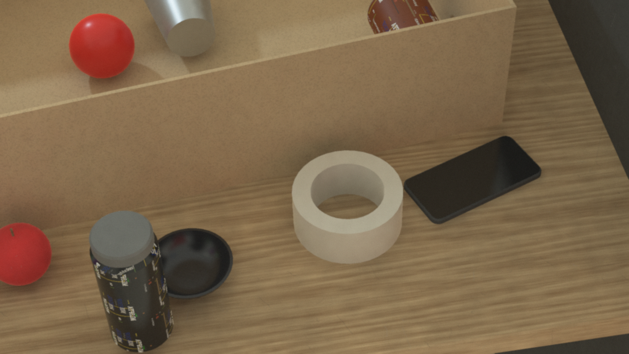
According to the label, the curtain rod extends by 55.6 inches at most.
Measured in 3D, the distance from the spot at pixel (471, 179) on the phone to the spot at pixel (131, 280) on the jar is 16 inches.
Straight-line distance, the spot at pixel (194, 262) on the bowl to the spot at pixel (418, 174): 10.3 inches.
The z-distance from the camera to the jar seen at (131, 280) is 42.2 inches.
